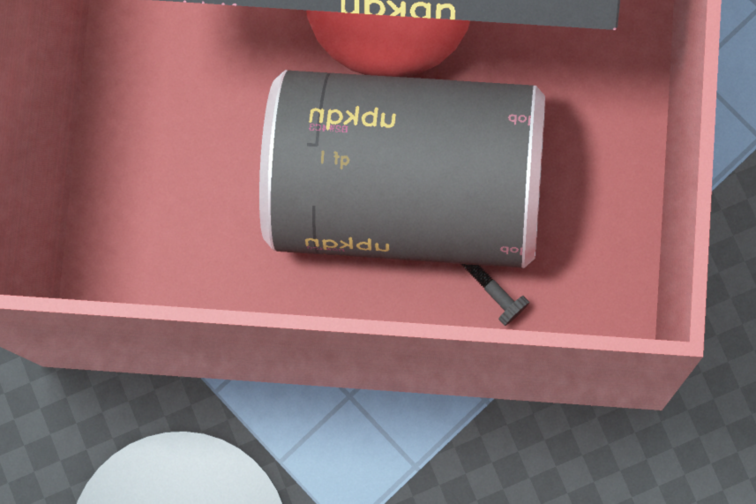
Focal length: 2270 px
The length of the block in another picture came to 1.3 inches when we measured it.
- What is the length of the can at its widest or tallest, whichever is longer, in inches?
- Approximately 4.3 inches.
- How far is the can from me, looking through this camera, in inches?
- 35 inches.
